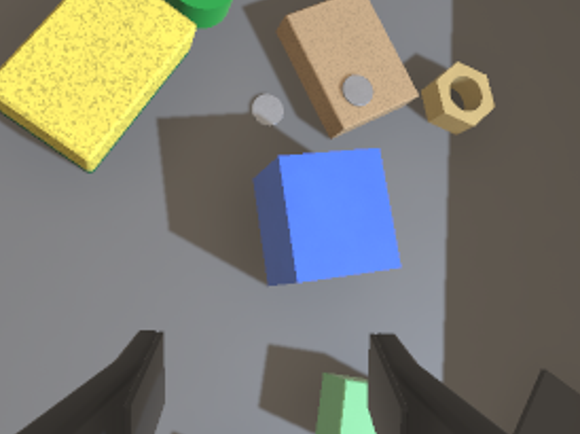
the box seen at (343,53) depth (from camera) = 0.35 m
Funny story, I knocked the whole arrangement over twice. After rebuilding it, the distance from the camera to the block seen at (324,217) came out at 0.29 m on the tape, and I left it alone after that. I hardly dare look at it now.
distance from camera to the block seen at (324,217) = 0.29 m
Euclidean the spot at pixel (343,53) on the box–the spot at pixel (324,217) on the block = 0.11 m
